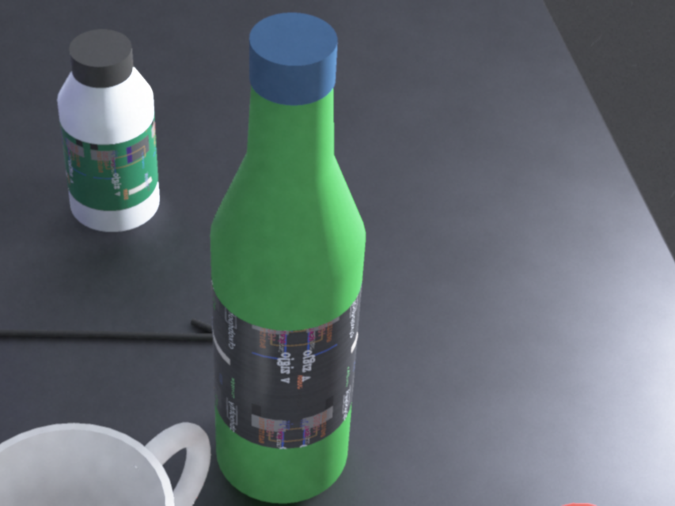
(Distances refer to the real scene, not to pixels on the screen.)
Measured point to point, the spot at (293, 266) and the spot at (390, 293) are 200 mm apart.
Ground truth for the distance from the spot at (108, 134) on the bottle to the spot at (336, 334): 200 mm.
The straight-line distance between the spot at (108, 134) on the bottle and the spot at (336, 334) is 200 mm.
